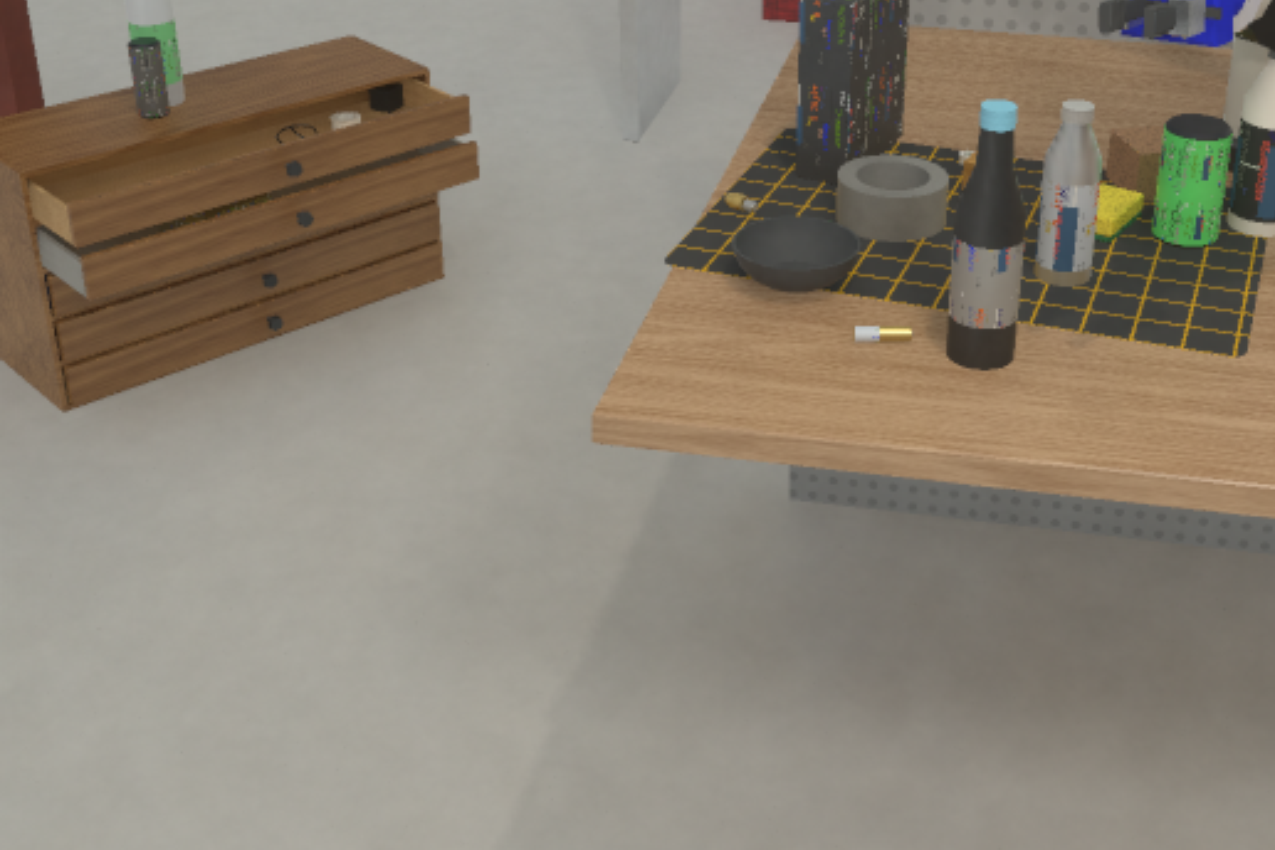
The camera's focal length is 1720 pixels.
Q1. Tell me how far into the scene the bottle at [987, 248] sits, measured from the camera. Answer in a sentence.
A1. I'd estimate 1.43 metres.

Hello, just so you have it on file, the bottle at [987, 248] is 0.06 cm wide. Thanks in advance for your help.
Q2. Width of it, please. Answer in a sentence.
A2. It looks closer to 0.06 metres, so I'd double-check that 0.06 cm.

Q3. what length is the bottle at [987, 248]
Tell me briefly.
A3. Approximately 0.24 metres.

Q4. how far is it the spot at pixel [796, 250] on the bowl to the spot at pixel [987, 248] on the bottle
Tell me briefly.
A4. approx 0.28 metres

